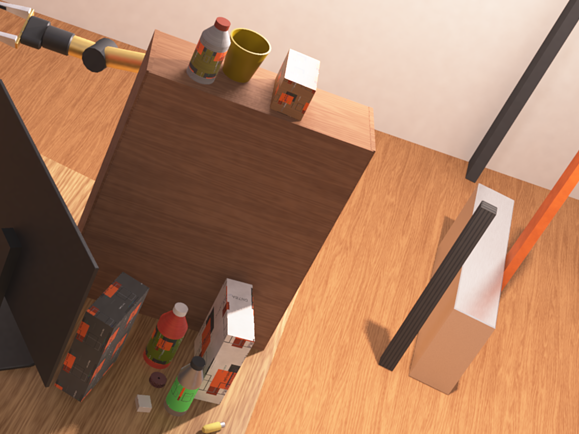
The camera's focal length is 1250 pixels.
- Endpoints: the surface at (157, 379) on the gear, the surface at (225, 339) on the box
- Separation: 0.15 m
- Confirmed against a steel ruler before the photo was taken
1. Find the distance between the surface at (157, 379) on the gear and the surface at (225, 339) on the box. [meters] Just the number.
0.15
